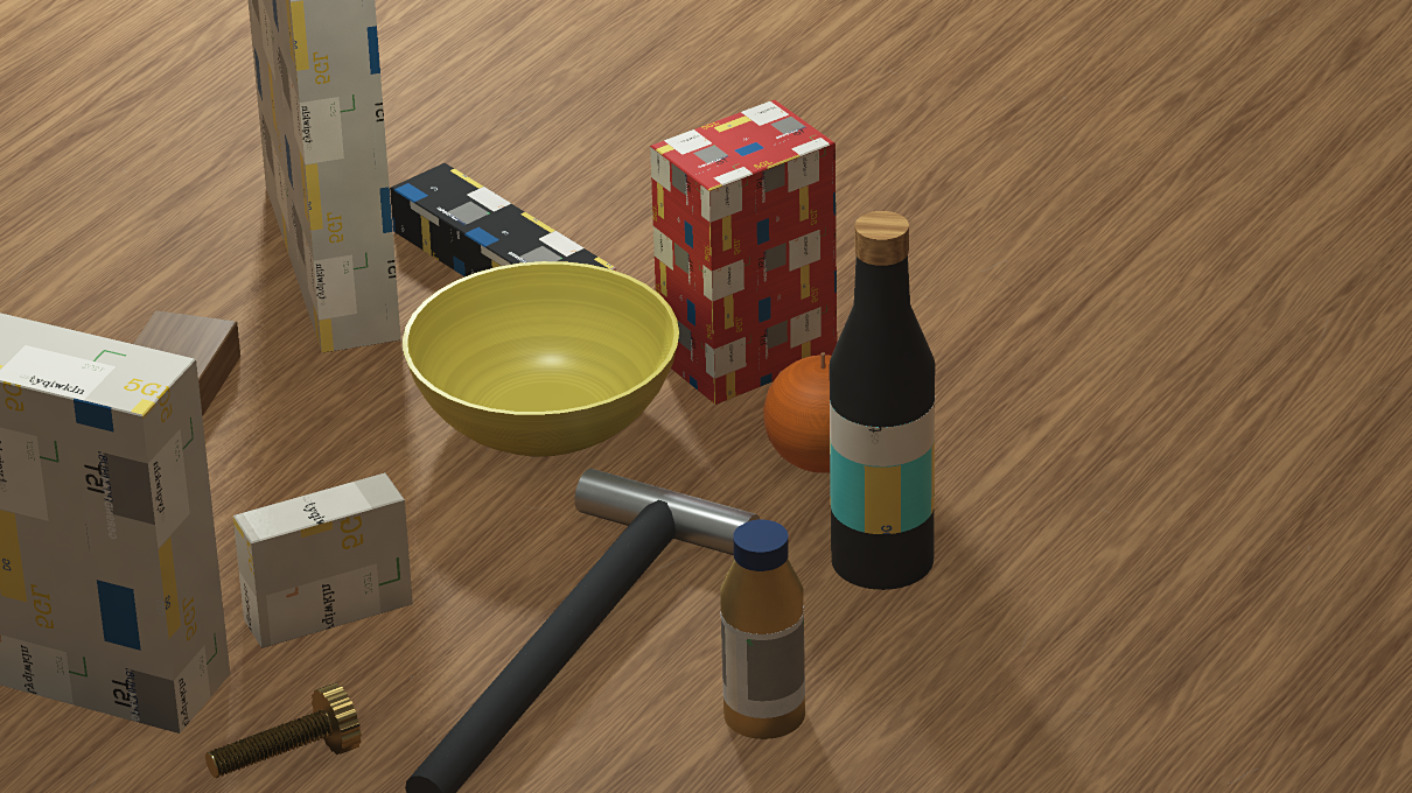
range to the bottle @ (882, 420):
251 centimetres.
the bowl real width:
16 centimetres.
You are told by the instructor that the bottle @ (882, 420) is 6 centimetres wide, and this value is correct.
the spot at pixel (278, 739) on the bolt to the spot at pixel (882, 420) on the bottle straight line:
39 centimetres.
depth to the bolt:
251 centimetres.
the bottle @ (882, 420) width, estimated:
6 centimetres.
